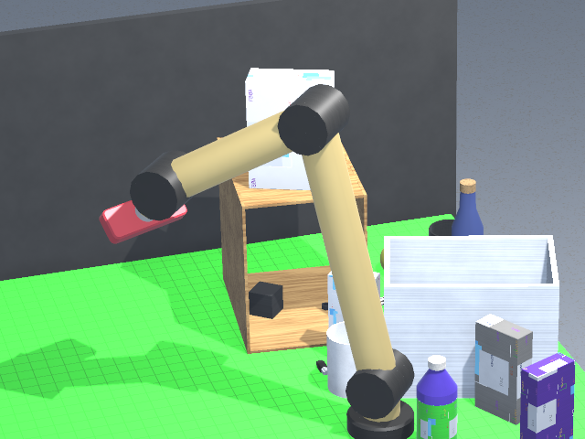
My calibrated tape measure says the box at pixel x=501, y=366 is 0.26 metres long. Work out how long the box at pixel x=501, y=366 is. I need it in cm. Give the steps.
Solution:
Real size ≈ 26.0 cm (your figure)
So the length is 26.0 cm.
